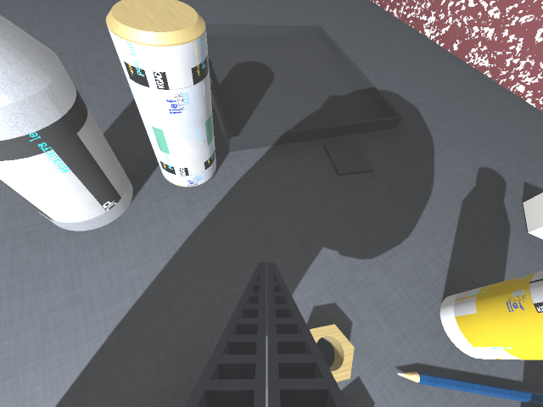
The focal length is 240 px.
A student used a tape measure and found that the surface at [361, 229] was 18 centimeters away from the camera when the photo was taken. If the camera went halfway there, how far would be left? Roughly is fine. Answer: 9 centimeters
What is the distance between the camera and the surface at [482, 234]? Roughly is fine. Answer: about 19 centimeters
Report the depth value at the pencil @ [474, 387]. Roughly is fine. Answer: about 13 centimeters
